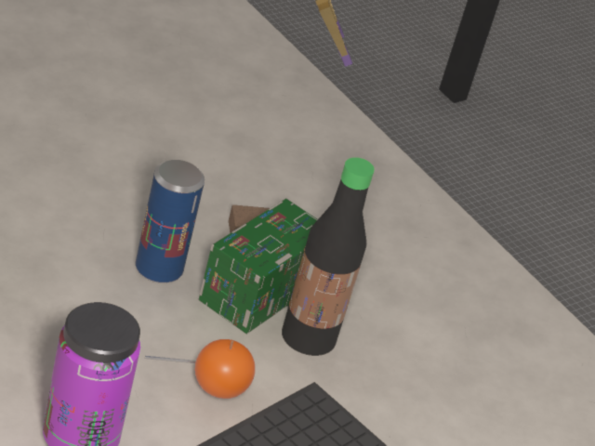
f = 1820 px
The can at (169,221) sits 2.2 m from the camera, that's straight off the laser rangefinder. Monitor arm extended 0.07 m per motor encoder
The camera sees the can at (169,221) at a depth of 2.2 m.
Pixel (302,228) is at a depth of 2.26 m.
